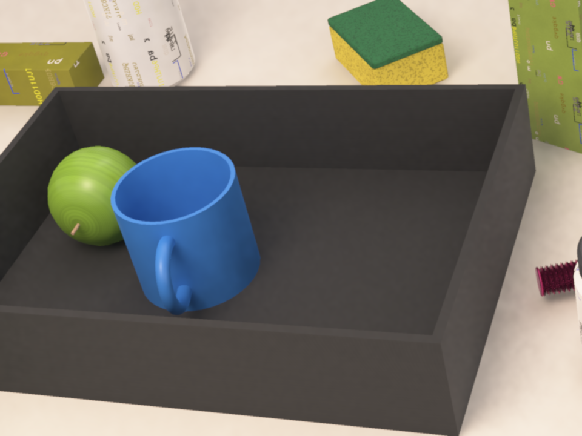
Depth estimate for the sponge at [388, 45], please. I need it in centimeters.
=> 103
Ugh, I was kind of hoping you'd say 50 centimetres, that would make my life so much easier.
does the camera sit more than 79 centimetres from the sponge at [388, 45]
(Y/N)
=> Y
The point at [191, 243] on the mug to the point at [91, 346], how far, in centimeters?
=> 10
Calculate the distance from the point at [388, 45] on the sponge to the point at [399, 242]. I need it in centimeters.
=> 21
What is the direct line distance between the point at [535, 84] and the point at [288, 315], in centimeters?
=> 25
